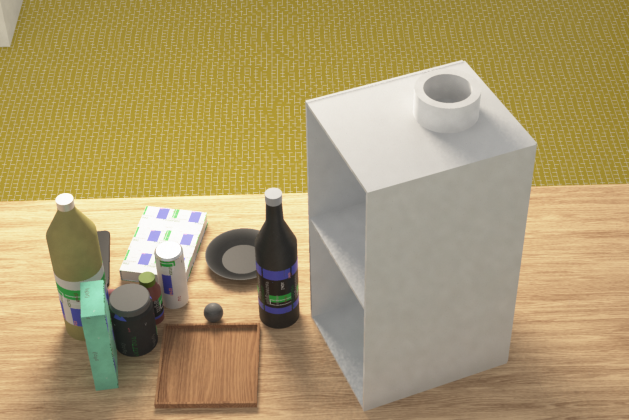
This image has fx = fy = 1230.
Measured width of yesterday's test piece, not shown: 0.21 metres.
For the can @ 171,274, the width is 0.05 metres.
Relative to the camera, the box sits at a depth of 2.09 metres.
